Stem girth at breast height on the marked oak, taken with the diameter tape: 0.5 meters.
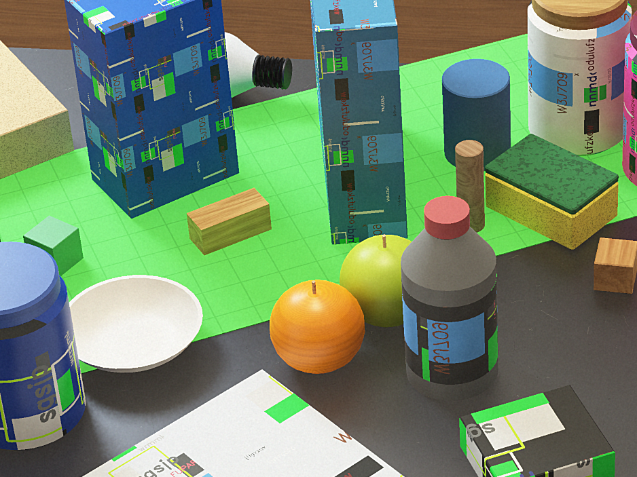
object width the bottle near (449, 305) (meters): 0.06
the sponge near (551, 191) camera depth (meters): 1.73
